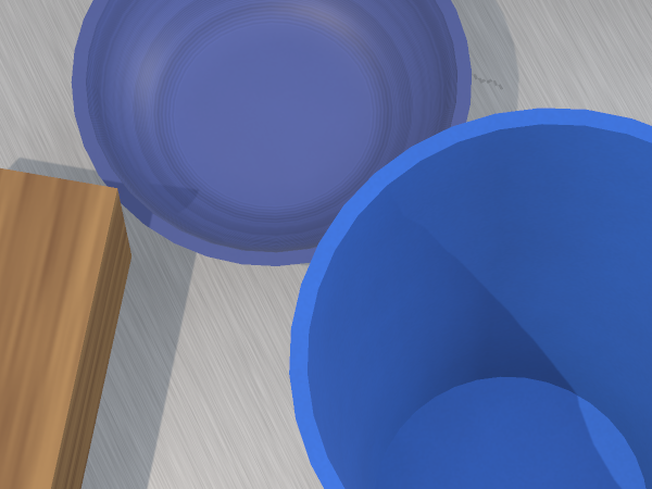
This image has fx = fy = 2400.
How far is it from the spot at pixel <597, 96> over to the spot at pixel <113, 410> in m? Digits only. 0.127
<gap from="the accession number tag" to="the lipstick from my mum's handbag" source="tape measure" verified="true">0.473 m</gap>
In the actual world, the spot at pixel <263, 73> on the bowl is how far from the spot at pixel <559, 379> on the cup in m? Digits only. 0.095
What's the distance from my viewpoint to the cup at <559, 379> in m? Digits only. 0.502
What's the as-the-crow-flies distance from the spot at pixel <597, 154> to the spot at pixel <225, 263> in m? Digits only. 0.123
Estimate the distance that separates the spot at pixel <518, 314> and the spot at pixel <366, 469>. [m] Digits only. 0.044
